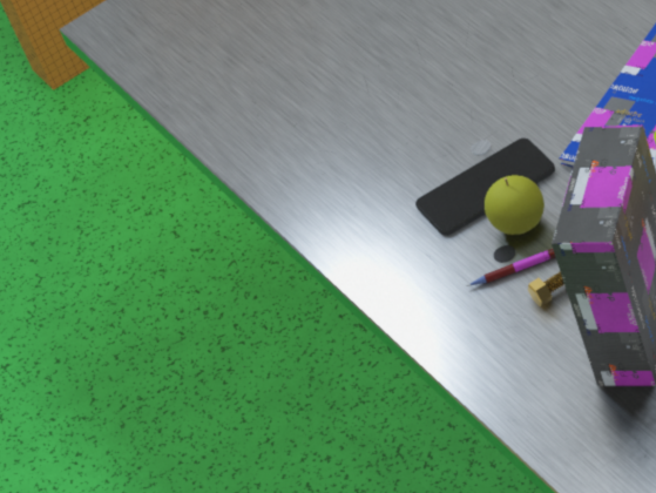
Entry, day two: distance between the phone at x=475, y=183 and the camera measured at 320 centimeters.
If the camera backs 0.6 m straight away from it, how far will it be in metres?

3.8 m.

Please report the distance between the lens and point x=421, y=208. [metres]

3.2 m.

